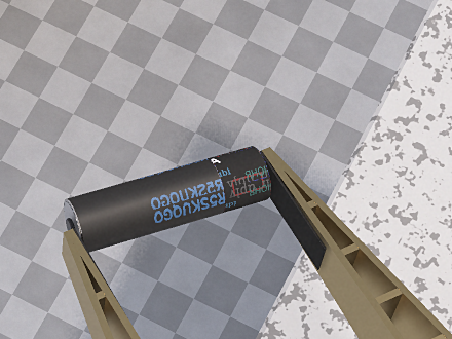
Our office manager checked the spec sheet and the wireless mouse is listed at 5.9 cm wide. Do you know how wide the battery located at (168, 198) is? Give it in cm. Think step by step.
Depth ≈ 54.2 cm
Edge pixels: (159, 172), (175, 226)
Apparent size = √((175 − 159)² + (226 − 172)²) = 56 px
Focal length ≈ 1700 px
True size = depth × apparent size / focal length = 54.2 × 56 / 1700 = 1.8 cm
